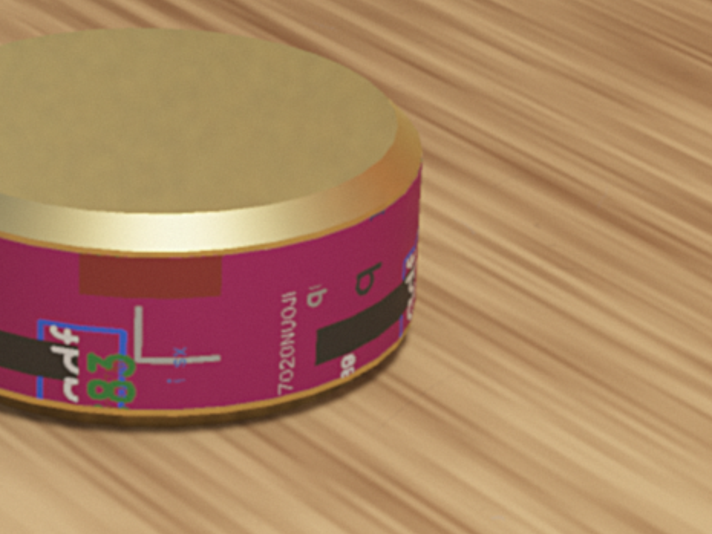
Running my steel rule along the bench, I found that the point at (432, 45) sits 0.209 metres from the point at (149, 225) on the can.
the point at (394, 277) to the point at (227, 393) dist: 0.041 metres
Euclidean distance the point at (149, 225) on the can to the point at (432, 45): 0.209 metres
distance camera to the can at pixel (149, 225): 0.626 metres
